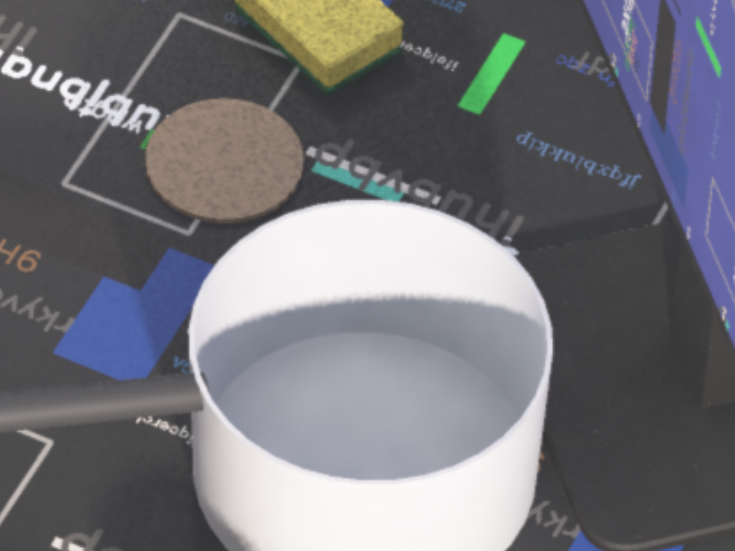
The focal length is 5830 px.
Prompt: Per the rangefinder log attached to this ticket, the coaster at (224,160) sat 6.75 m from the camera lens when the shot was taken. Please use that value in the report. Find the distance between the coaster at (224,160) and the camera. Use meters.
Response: 6.75 m

